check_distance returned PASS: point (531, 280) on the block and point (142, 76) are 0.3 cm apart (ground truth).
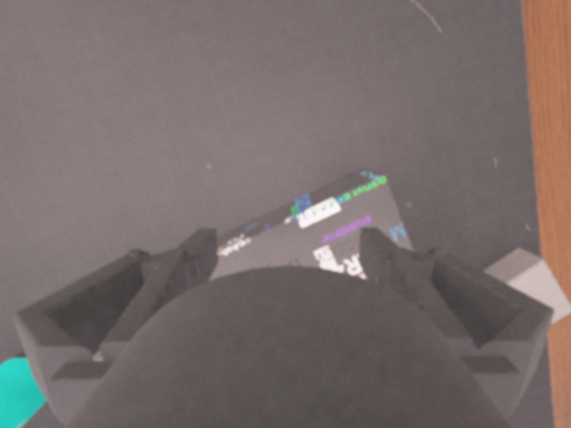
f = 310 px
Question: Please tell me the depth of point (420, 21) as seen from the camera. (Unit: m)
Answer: 0.206 m

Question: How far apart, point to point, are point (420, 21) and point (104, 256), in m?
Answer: 0.279 m

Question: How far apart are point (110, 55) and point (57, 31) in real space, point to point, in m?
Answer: 0.034 m

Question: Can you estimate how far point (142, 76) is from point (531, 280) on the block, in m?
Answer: 0.3 cm can't be right. It looks like about 0.305 m.

